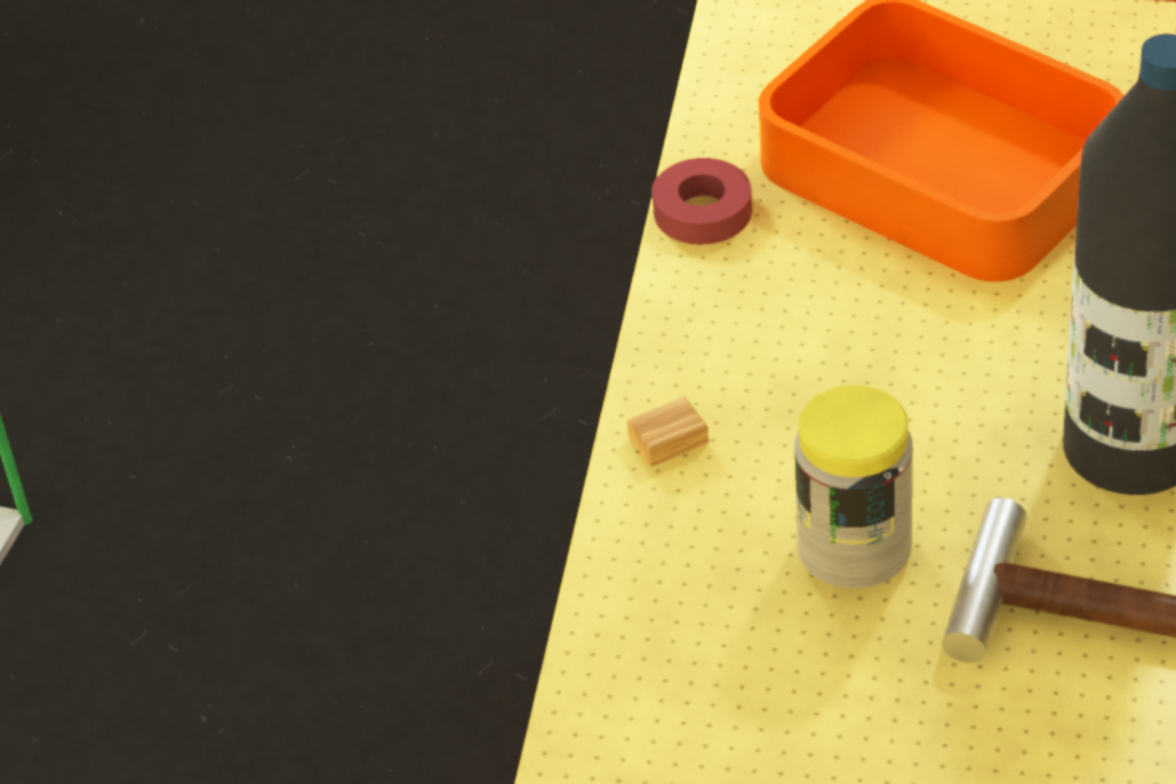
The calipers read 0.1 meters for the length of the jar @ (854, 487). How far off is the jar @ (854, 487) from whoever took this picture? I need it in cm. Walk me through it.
Actual size ~ 10.0 cm (given)
Edges: (854, 385), (854, 587)
Size in the image = 587 - 385 = 202 px
Focal length ~ 3030 px
Depth = focal length * actual size / size in the image = 3030 * 10.0 / 202 = 150.0 cm
